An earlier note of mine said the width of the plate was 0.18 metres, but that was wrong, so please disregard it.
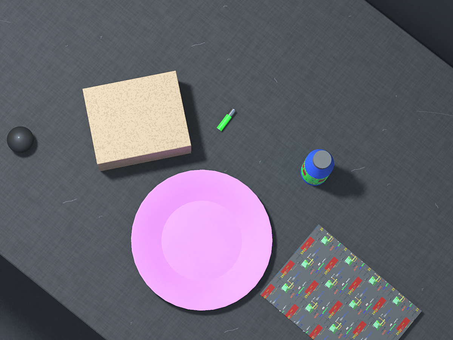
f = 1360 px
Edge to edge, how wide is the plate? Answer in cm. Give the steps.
Distance from the camera ~ 232.3 cm
Opposite edges: (152, 190), (251, 289)
Span in pixels = sqrt((251 - 152)**2 + (289 - 190)**2) = 140 px
Physical span = distance from the camera * span in pixels / focal length = 232.3 * 140 / 1360 = 23.9 cm
